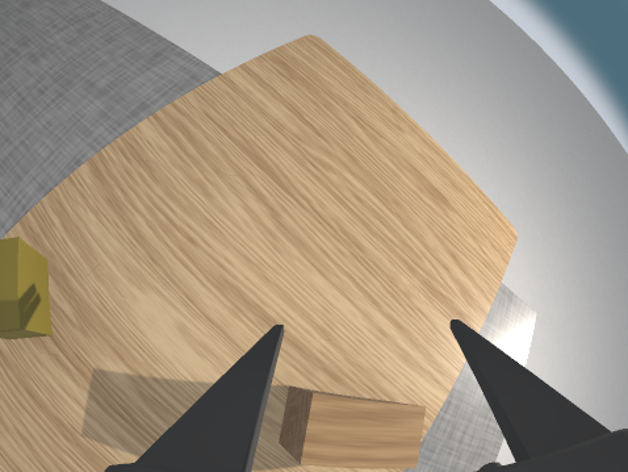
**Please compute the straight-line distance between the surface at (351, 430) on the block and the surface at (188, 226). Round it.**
About 6 in, straight-line.

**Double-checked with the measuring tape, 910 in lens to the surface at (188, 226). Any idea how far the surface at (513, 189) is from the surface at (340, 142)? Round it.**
The distance is about 71 in.

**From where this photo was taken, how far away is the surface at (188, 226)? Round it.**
That 910 in doesn't fit this picture. I'd estimate 8 in.

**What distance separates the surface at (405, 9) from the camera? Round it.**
79 in.

